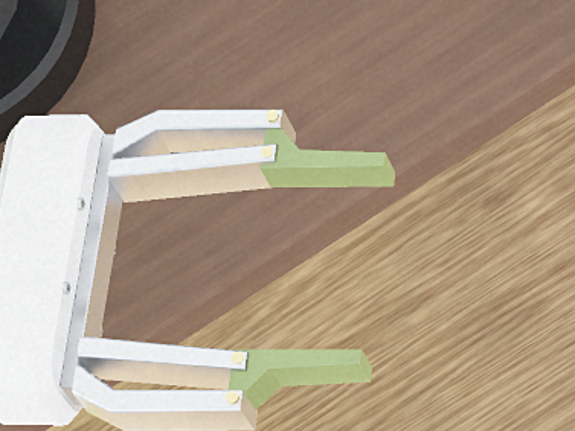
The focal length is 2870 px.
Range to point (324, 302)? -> 197 cm
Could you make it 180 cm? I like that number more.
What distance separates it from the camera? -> 197 cm
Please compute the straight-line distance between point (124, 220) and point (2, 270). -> 23 cm
